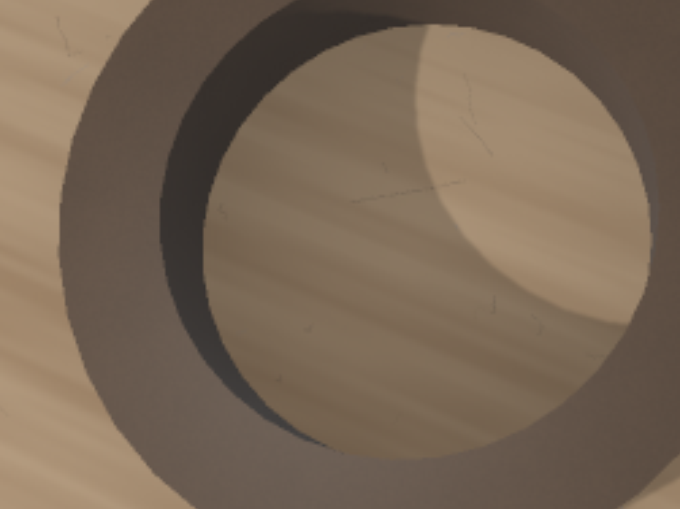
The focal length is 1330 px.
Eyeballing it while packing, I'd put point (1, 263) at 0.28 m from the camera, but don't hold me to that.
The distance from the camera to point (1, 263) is 0.236 m.
